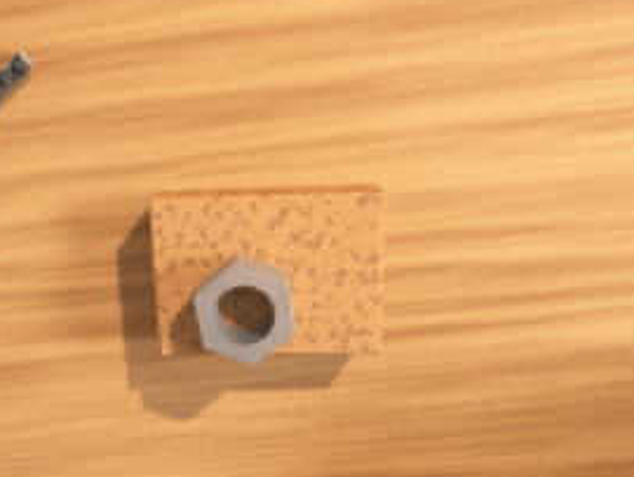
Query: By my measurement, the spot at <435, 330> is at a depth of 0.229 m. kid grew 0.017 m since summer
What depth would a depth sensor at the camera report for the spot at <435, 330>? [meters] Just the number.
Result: 0.229
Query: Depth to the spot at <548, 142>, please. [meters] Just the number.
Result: 0.22
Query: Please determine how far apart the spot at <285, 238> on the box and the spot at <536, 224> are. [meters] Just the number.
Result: 0.081
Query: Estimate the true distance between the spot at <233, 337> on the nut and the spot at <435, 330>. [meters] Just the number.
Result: 0.072
